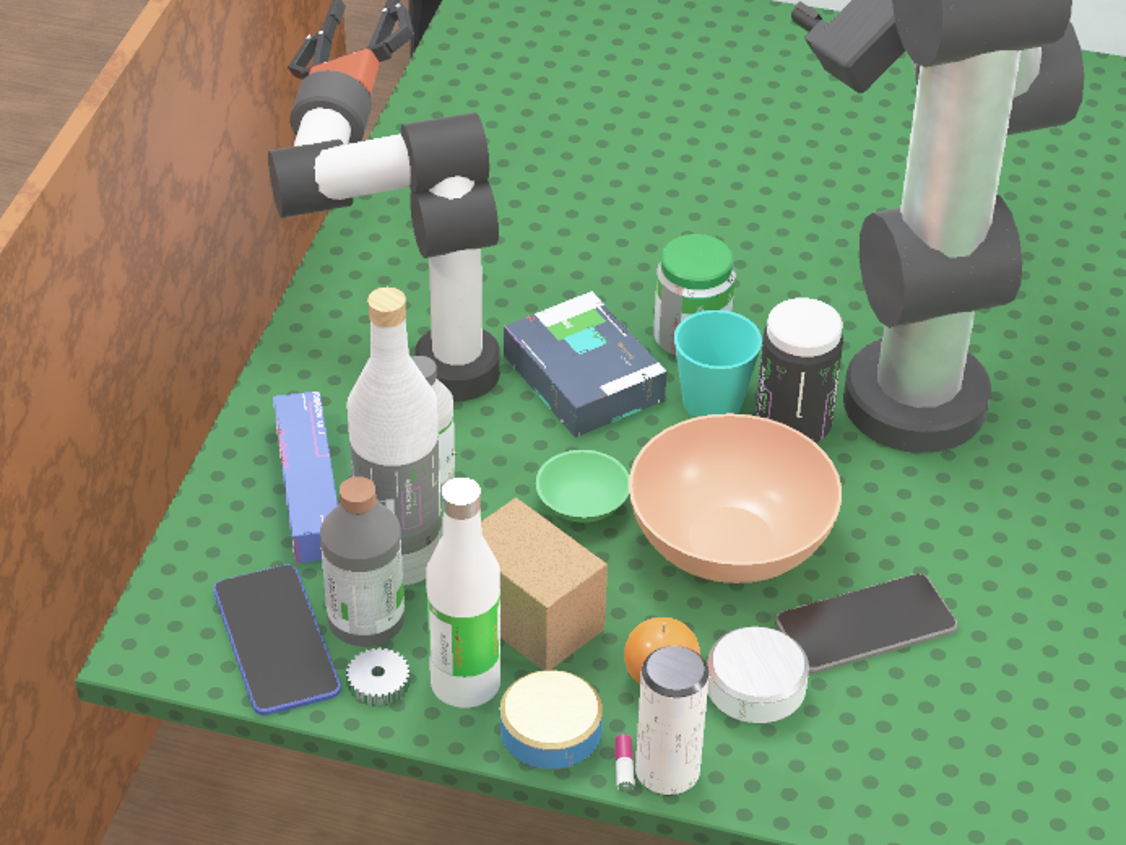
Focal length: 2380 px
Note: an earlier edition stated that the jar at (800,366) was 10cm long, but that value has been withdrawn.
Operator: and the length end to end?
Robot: approximately 12cm
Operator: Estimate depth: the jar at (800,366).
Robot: approximately 215cm
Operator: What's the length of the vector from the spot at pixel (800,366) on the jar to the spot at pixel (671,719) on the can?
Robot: approximately 43cm
